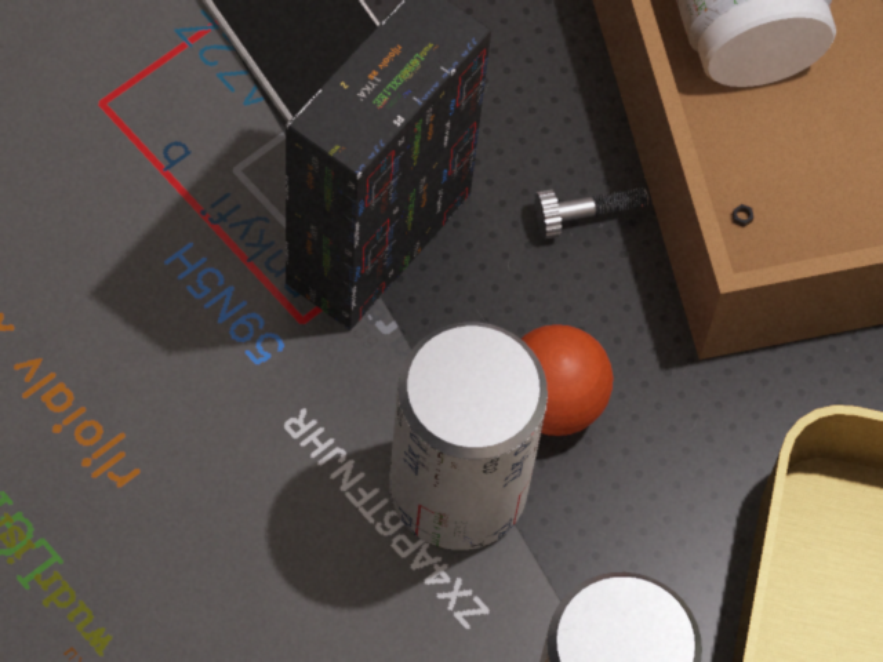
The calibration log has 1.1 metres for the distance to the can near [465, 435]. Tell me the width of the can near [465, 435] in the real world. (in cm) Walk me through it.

Distance from the camera = 110.0 cm (as stated)
Opposite edges: (395, 429), (537, 443)
Span in the image = √((537 - 395)² + (443 - 429)²) = 143 px
Focal length ≈ 2800 px
Actual span = distance from the camera × span in the image / focal length = 110.0 × 143 / 2800 = 5.6 cm
